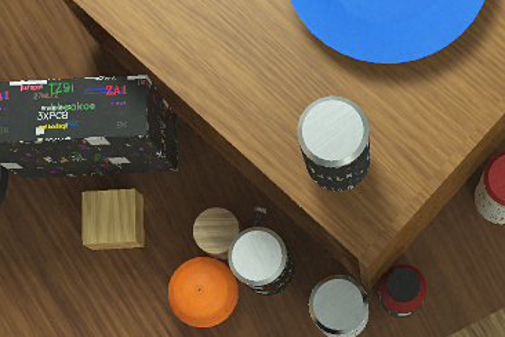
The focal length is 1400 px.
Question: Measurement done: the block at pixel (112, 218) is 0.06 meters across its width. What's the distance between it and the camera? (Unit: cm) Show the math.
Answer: Physical size ≈ 6.0 cm (your figure)
Opposite edges: (83, 220), (143, 218)
Size in pixels = √((143 − 83)² + (220 − 218)²) = 60 px
Depth = focal length × physical size / size in pixels = 1400 × 6.0 / 60 = 140.0 cm
